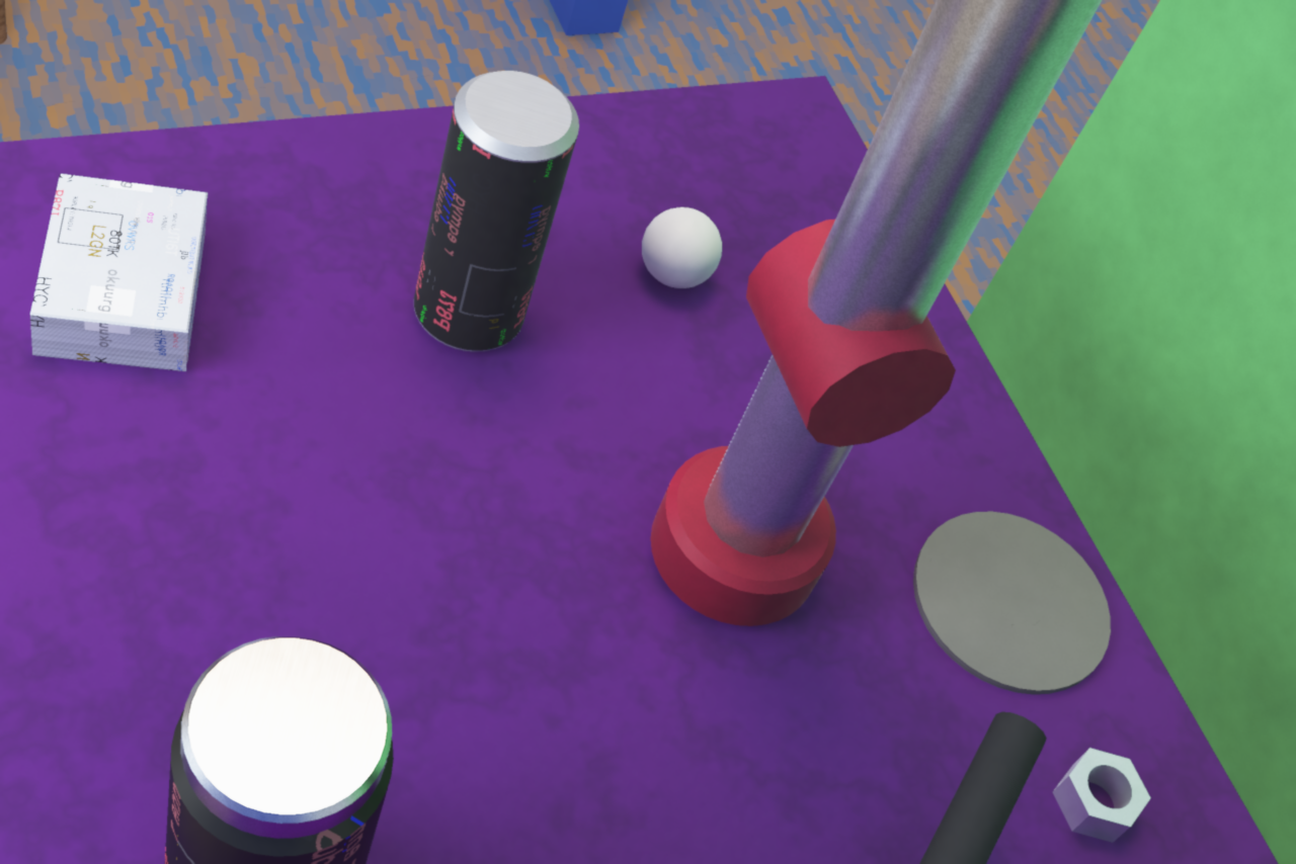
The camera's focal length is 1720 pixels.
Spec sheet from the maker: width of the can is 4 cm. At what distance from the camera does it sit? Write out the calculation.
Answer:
Real span = 4.0 cm, as given
Edge pixels: (435, 196), (551, 225)
Span in the image = √((551 − 435)² + (225 − 196)²) = 120 px
Depth = focal length × real span / span in the image = 1720 × 4.0 / 120 = 57.3 cm
